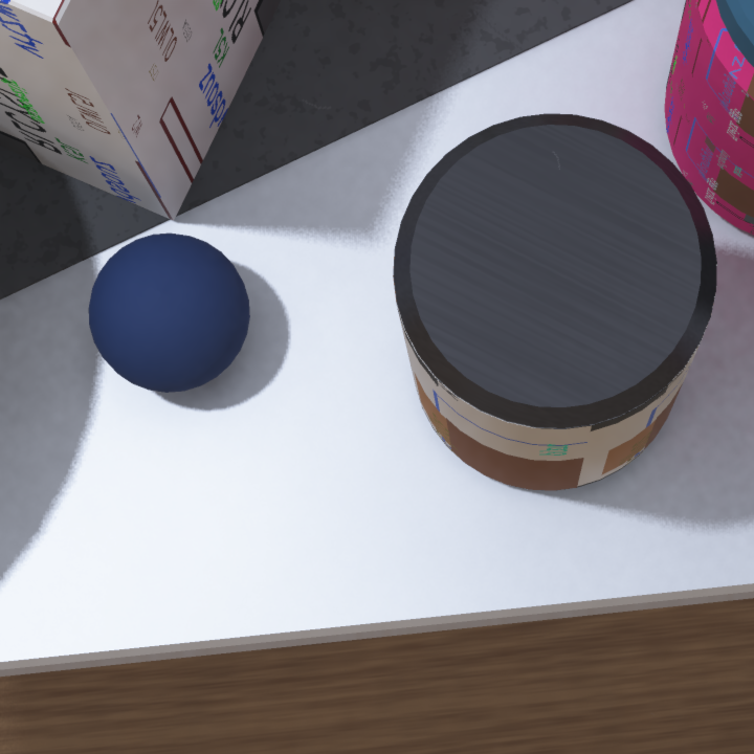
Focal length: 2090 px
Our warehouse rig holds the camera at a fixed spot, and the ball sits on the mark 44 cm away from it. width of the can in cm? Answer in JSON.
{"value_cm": 6}
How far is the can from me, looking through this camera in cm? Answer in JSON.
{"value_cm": 38}
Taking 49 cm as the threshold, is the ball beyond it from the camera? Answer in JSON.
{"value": false}
